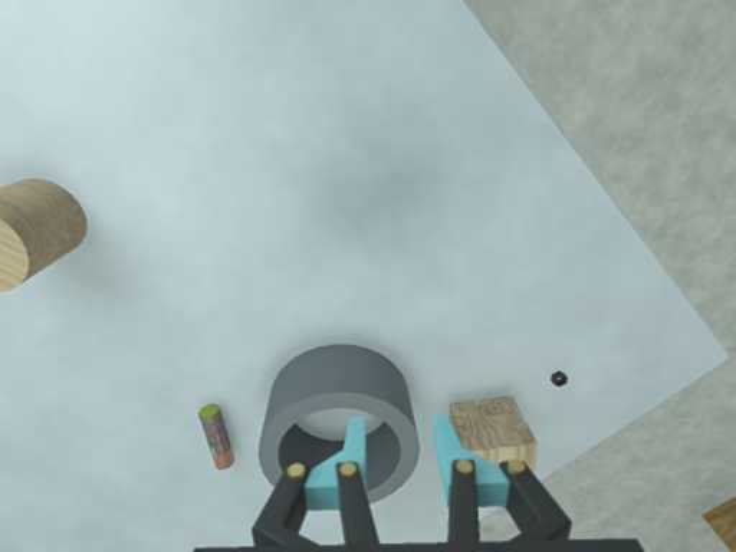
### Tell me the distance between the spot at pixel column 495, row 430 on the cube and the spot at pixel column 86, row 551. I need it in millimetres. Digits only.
356

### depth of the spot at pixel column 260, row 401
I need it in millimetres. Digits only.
304

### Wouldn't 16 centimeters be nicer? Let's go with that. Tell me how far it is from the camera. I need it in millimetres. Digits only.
304

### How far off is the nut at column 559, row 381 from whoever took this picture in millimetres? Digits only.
309

